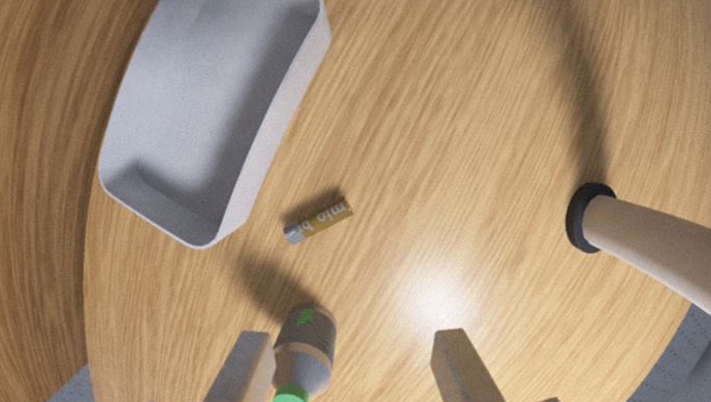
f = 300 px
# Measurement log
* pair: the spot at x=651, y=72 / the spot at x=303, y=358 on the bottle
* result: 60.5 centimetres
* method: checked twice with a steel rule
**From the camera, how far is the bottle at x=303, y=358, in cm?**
about 23 centimetres

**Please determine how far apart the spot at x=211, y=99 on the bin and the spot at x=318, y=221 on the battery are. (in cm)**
about 17.7 centimetres

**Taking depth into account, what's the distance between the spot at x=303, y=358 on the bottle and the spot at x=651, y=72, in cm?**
60.5 centimetres

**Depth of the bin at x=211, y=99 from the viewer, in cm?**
about 28.2 centimetres

